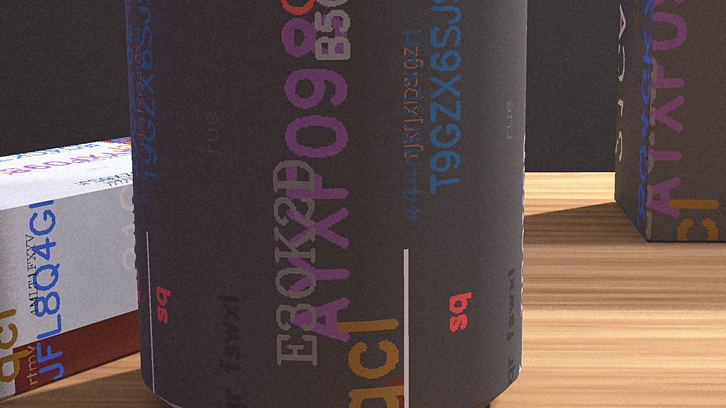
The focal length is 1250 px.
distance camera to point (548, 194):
442 mm
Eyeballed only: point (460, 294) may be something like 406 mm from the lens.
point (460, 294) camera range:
209 mm
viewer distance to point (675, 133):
358 mm
